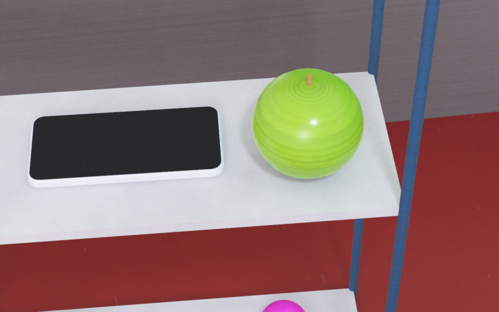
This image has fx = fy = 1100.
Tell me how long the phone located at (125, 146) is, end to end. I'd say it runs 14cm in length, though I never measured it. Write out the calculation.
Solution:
Depth ~ 85.5 cm
Opposite edges: (29, 152), (222, 140)
Span in pixels = sqrt((222 - 29)**2 + (152 - 140)**2) = 193 px
Real span = depth * span in pixels / focal length = 85.5 * 193 / 1100 = 15.0 cm
